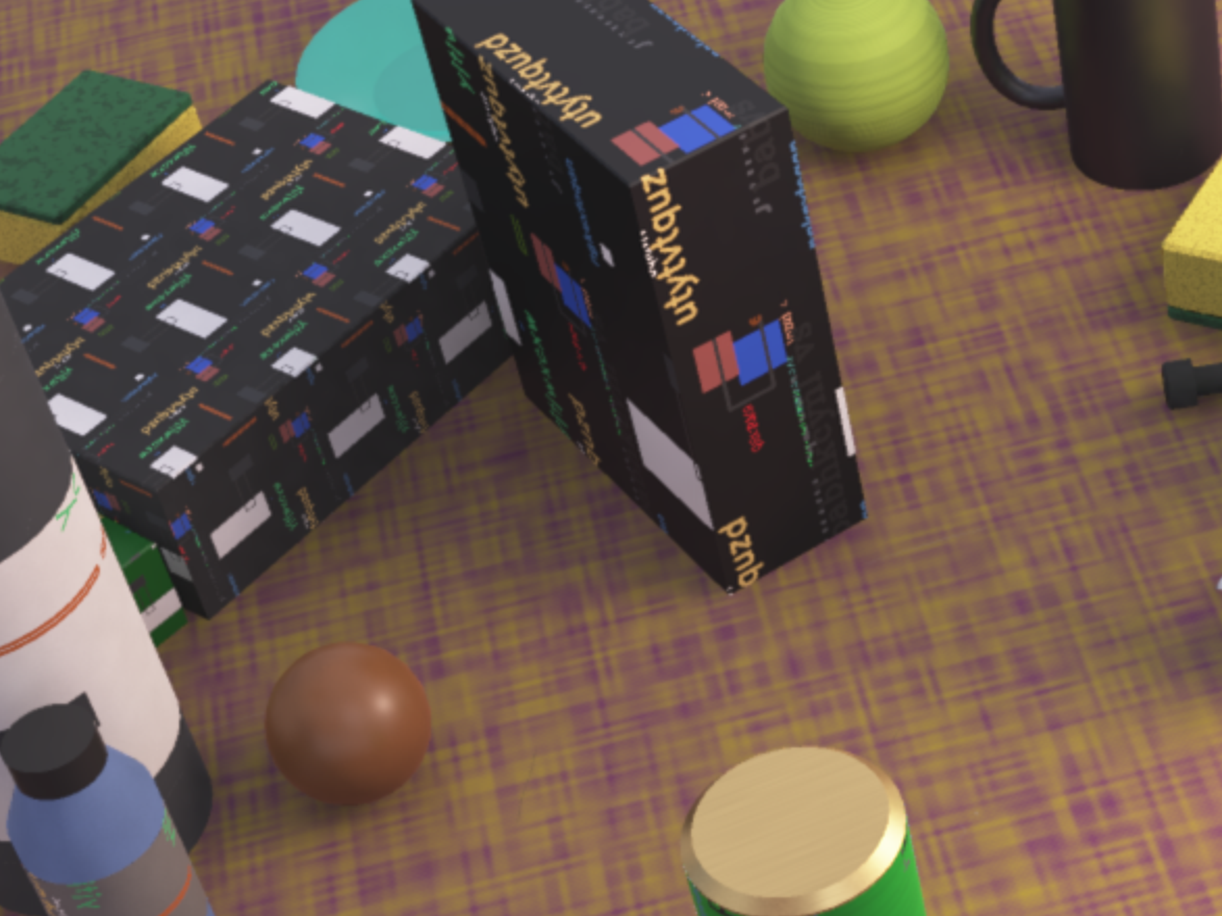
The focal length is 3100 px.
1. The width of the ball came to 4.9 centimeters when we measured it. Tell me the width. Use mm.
49mm
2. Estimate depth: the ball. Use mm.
941mm
